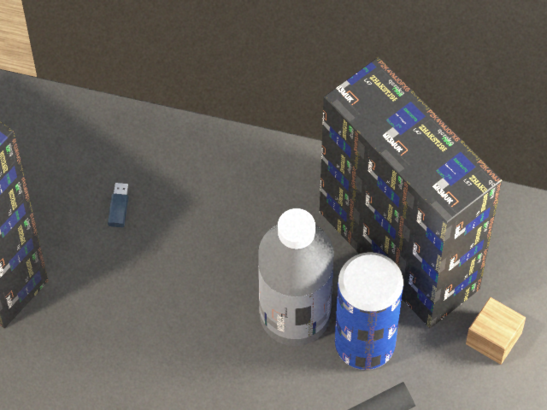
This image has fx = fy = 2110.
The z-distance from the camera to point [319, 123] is 2.5 metres.
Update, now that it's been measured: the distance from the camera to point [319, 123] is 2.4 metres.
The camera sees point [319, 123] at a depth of 2.4 metres.
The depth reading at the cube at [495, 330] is 1.74 metres.
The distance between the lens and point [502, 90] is 2.24 metres.
